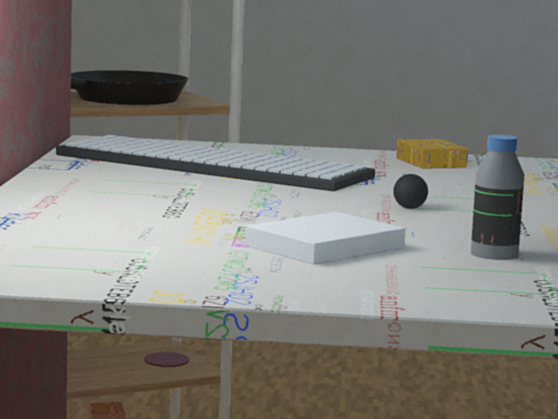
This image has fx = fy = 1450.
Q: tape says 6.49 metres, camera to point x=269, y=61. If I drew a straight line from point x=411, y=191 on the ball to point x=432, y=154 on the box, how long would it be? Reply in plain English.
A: The Euclidean distance from point x=411, y=191 on the ball to point x=432, y=154 on the box measures 0.39 metres.
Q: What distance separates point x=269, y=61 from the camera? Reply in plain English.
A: Point x=269, y=61 is at a depth of 6.49 metres.
